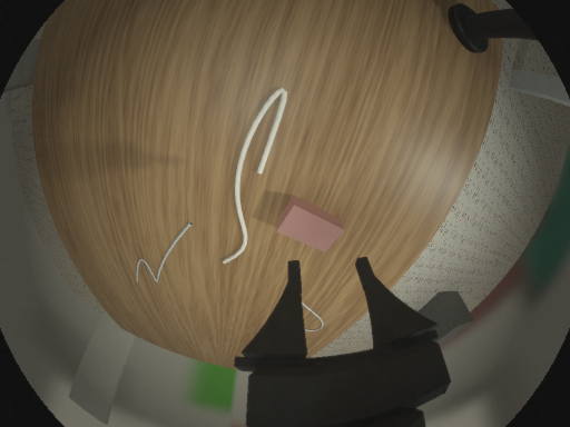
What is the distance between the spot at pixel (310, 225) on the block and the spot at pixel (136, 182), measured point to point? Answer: 294 millimetres
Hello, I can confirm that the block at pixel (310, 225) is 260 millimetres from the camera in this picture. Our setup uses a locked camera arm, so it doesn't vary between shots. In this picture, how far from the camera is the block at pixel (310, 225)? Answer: 260 millimetres
